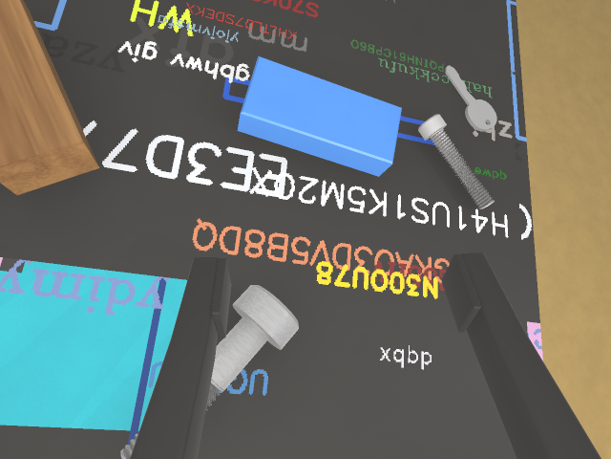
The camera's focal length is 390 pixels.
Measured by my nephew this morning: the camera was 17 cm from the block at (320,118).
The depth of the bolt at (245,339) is 13.7 cm.
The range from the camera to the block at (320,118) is 17 cm.
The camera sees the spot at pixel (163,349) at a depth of 14.7 cm.
